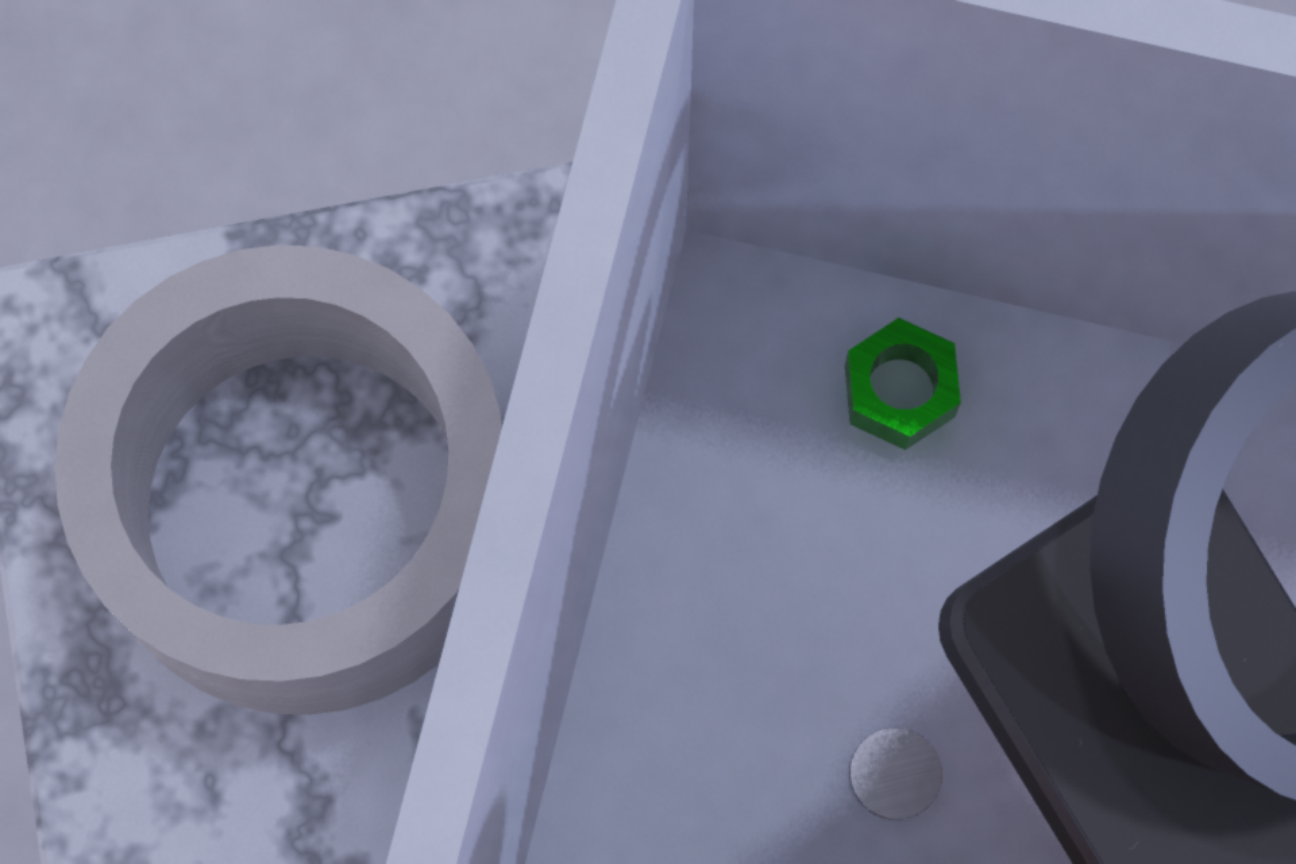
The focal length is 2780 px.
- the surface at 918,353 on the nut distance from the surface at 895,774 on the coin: 4 inches
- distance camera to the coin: 25.6 inches
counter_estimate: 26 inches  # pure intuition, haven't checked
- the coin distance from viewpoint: 25.6 inches
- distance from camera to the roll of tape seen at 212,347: 25.8 inches
